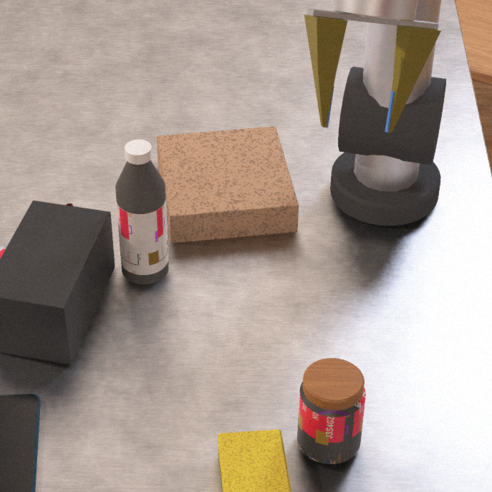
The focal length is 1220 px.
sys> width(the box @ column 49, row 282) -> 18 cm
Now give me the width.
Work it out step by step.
Physical size ≈ 18.0 cm, as given
Answer: 18.0 cm
